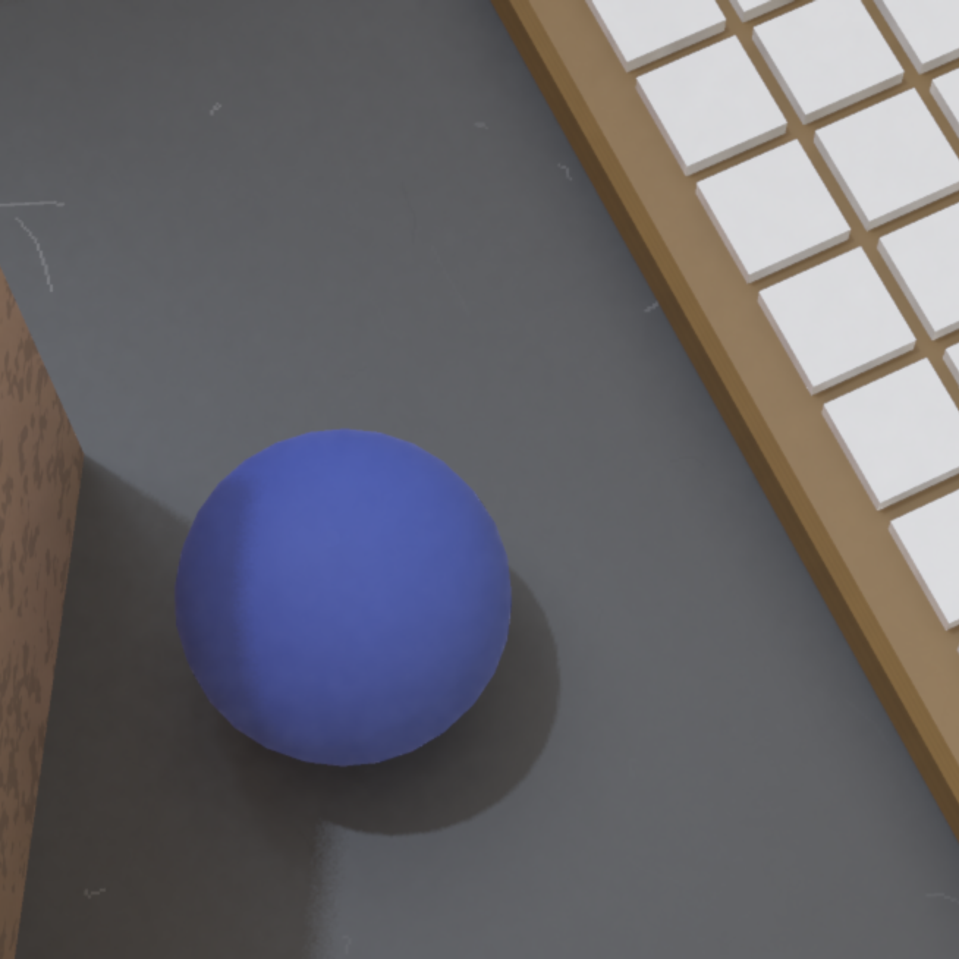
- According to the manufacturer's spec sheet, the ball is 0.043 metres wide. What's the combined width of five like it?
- 0.215 metres
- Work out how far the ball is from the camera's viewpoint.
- 0.309 metres
